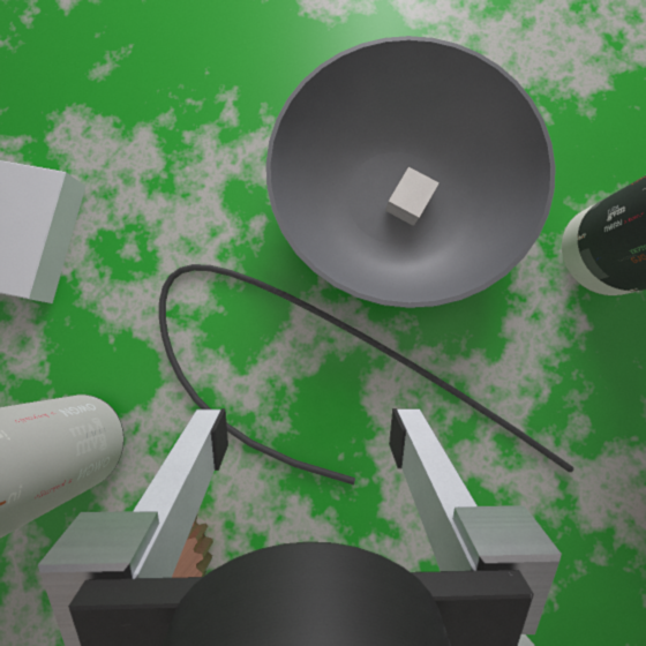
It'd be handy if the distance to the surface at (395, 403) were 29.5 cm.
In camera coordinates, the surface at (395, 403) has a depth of 22.4 cm.
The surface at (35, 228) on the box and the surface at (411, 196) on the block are 27.1 cm apart.
